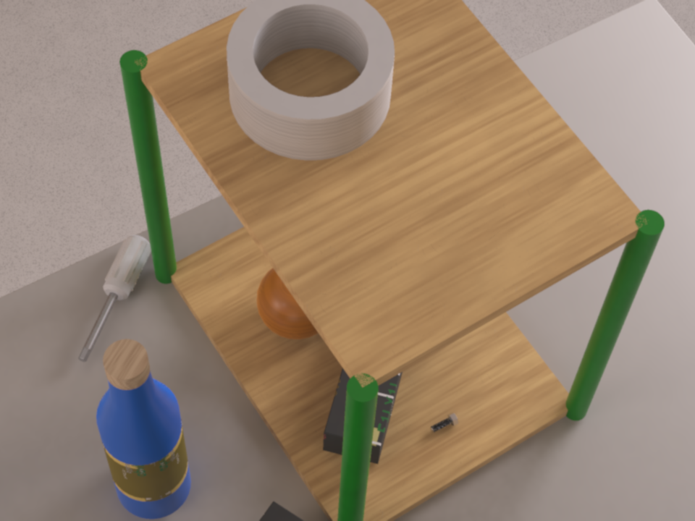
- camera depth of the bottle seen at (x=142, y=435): 1072 mm
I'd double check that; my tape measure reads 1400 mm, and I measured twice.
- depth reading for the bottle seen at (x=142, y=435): 1400 mm
